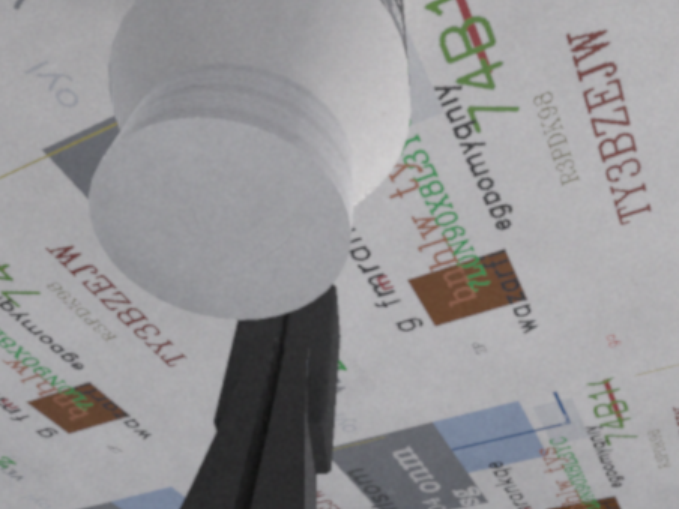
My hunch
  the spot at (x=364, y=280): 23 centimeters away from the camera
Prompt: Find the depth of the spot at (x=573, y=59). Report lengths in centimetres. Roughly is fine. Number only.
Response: 15

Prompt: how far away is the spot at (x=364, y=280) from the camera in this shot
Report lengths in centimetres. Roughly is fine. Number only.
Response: 21

